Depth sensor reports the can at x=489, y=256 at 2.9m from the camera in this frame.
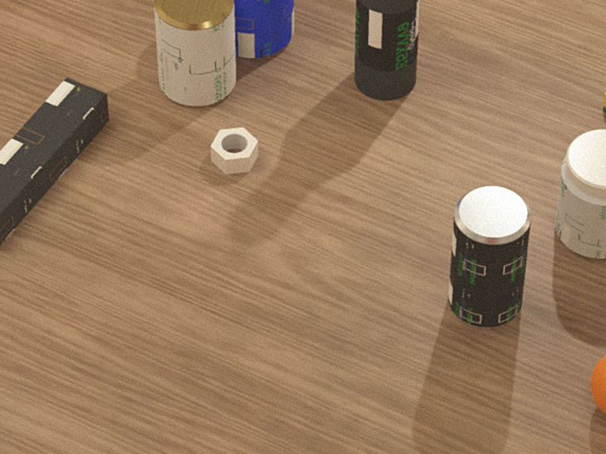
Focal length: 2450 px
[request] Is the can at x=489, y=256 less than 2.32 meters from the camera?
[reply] no
